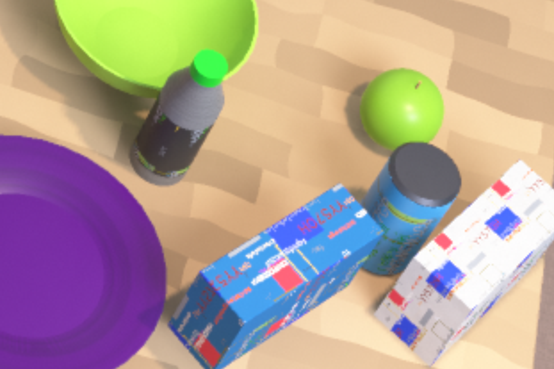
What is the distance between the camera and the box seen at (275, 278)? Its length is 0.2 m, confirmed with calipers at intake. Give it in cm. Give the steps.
Physical size ≈ 20.0 cm (from the question)
Opposite edges: (181, 340), (368, 216)
Size in pixels = sqrt((368 - 181)^2 + (340 - 216)^2) = 224 px
Focal length ≈ 3070 px
Distance = focal length * physical size / size in pixels = 3070 * 20.0 / 224 = 274.1 cm
